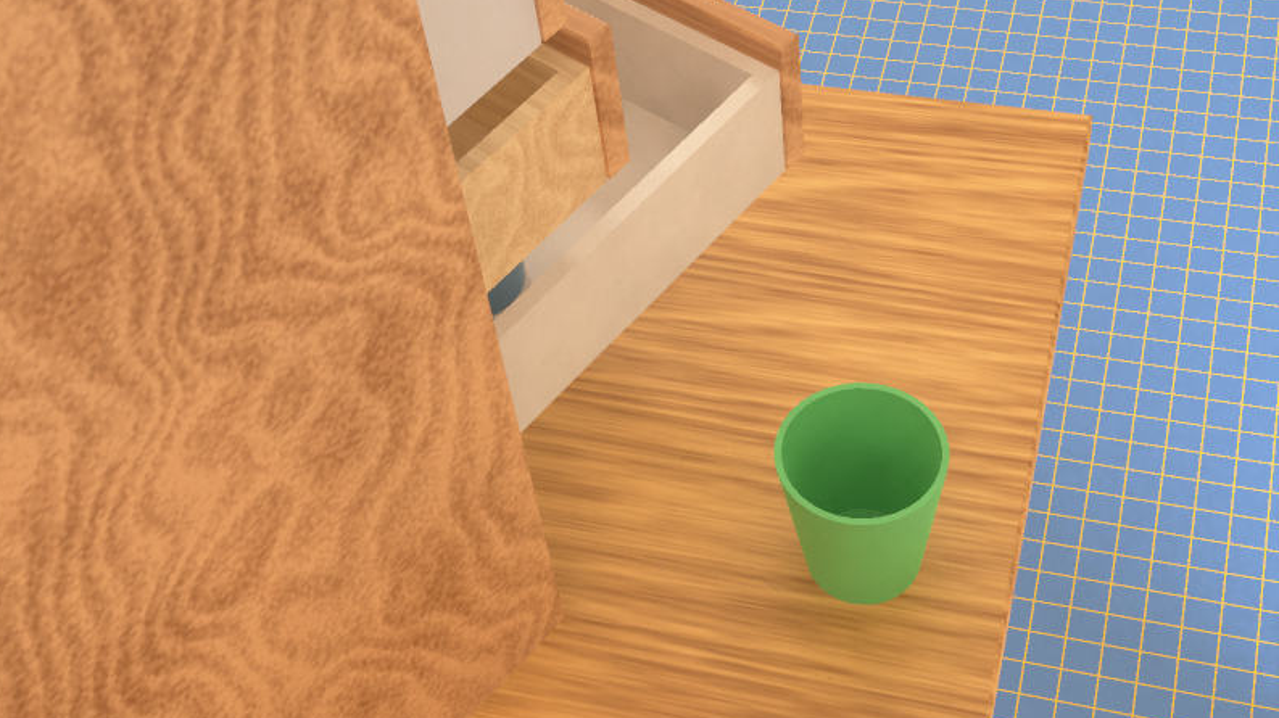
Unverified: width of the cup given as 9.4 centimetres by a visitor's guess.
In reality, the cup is 6.8 centimetres wide.
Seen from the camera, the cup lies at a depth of 88.4 centimetres.
